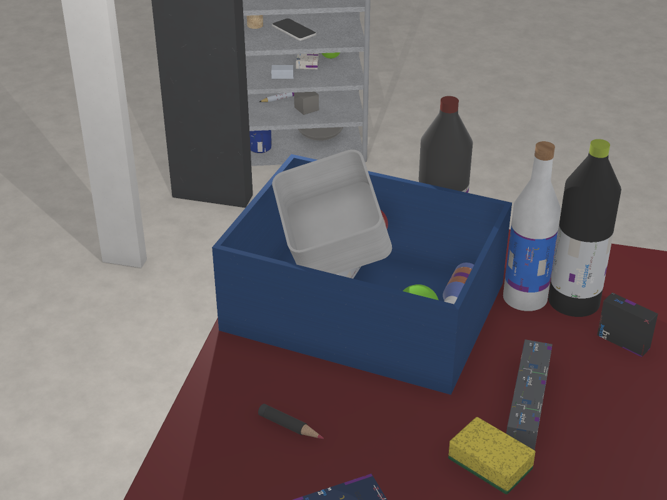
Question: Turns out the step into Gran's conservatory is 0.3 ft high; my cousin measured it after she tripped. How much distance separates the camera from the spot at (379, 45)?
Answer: 14.4 ft.

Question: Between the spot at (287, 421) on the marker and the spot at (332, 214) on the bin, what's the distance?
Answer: 1.2 ft.

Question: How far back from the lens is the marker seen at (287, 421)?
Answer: 5.3 ft.

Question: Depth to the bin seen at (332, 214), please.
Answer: 5.9 ft.

